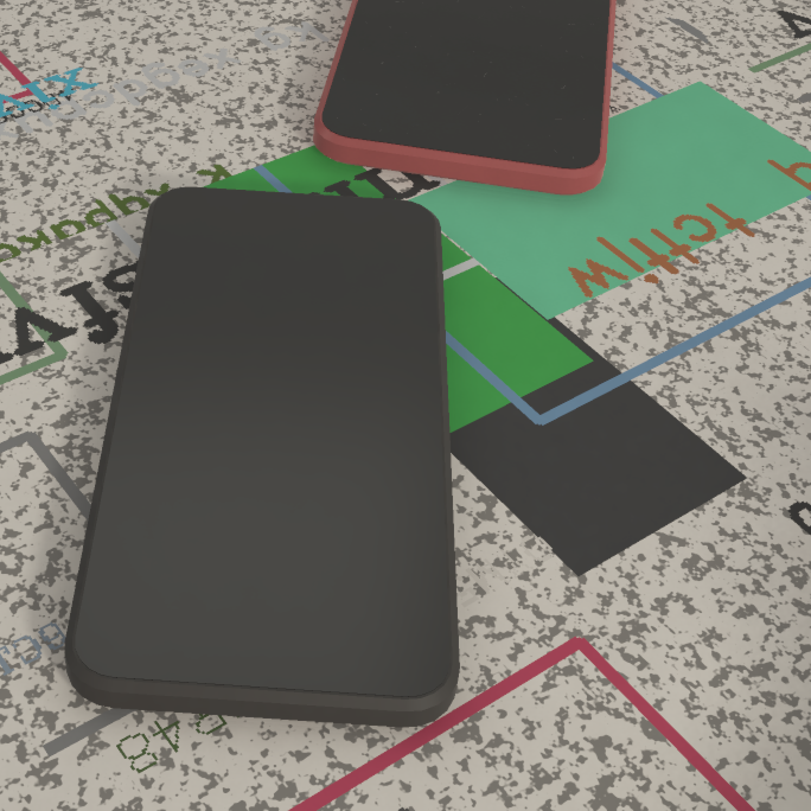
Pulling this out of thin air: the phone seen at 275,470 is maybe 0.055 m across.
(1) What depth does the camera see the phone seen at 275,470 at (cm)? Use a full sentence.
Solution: Measured from the camera, the phone seen at 275,470 is 29.9 cm away.
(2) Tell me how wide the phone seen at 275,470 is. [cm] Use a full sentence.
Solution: The physical width of the phone seen at 275,470 comes out to 7.1 cm.
